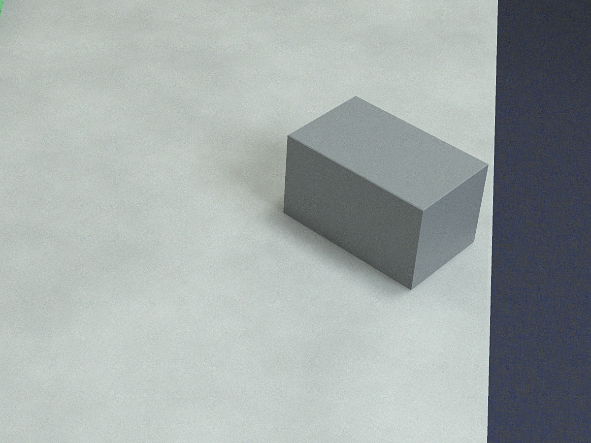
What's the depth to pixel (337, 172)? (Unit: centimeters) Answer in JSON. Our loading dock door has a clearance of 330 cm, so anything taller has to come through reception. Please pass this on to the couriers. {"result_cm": 56.1}
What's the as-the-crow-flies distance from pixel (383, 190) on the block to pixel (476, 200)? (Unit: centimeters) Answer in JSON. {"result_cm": 5.6}
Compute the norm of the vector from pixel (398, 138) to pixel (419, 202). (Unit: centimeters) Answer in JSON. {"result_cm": 5.2}
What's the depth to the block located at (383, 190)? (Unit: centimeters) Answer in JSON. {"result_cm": 54.4}
